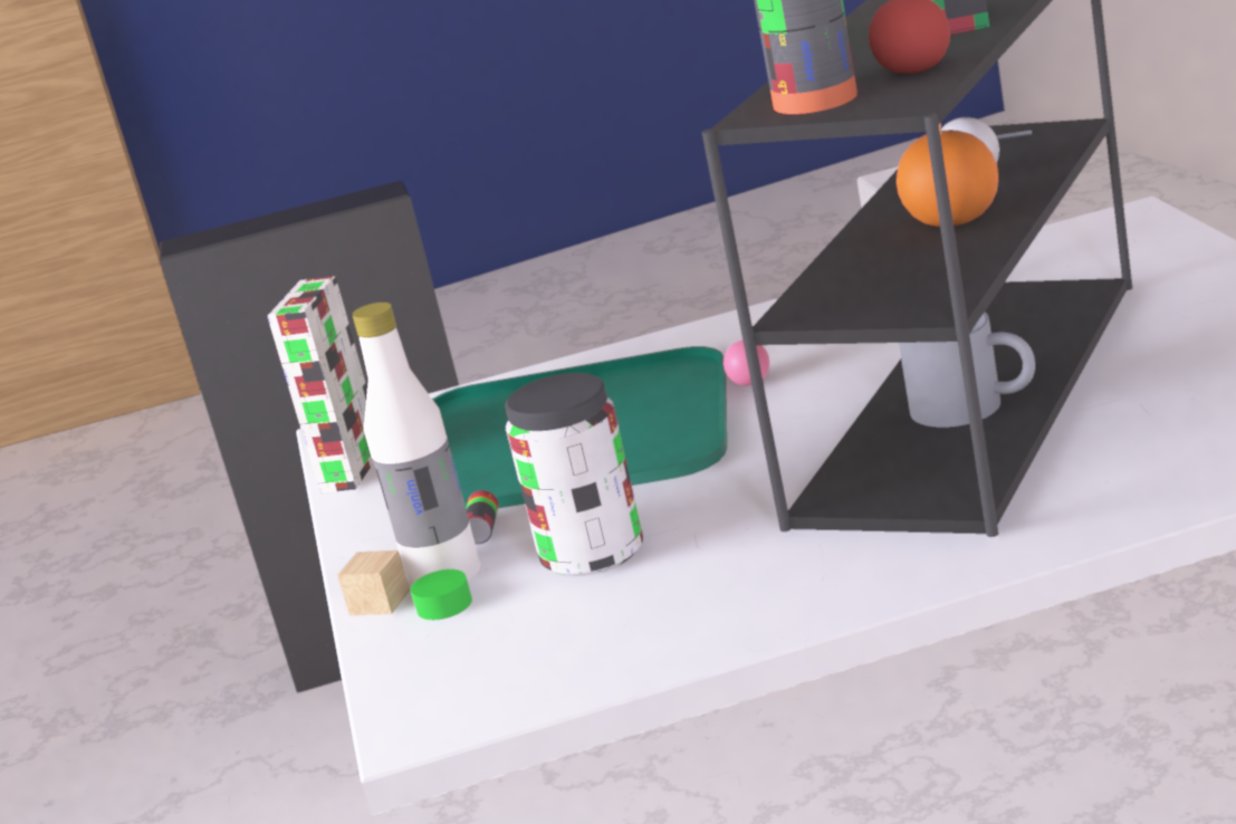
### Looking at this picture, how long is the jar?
approximately 0.16 meters

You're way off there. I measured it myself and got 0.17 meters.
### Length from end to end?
0.17 meters

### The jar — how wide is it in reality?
approximately 0.09 meters

